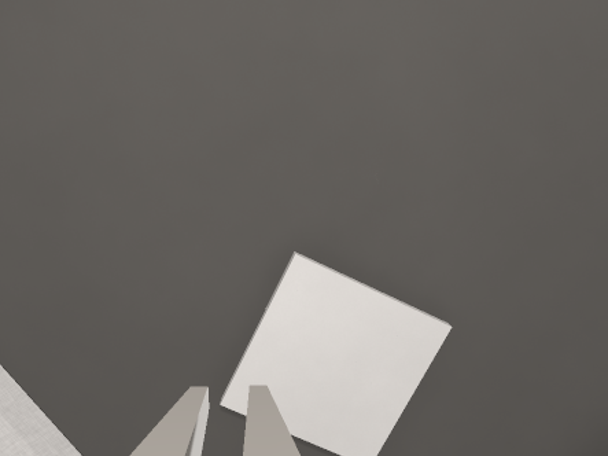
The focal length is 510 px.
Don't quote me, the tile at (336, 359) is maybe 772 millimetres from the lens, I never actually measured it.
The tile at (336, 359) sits 243 millimetres from the camera.
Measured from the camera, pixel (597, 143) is 244 millimetres away.
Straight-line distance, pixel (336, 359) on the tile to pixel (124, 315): 103 millimetres.
